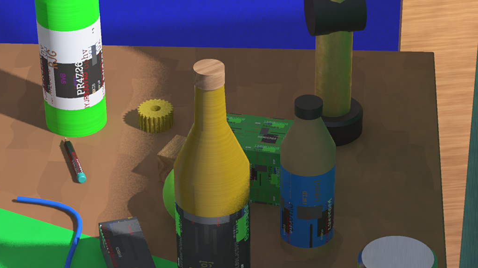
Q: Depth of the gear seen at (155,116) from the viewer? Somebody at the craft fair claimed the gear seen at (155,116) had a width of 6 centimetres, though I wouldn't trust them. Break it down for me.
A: Real span ≈ 4.3 cm
Edge pixels: (138, 117), (173, 115)
Span in pixels = √((173 - 138)² + (117 - 115)²) = 35 px
Focal length ≈ 1640 px
Distance from the camera = focal length · real span / span in pixels = 1640 · 4.3 / 35 = 201.5 cm
